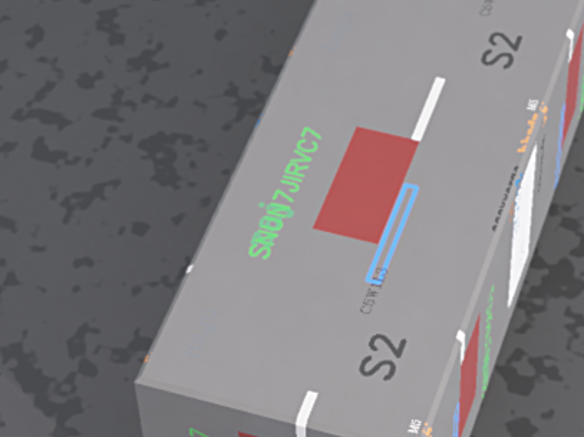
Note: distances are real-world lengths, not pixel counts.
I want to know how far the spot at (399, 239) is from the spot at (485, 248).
1.3 cm
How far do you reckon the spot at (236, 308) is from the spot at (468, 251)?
3.7 cm
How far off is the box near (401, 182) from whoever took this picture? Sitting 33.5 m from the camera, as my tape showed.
Roughly 33.5 cm. The 33.5 m figure must have the wrong number or unit.
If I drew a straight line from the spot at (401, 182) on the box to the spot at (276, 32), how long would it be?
8.4 cm
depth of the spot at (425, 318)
31.7 cm
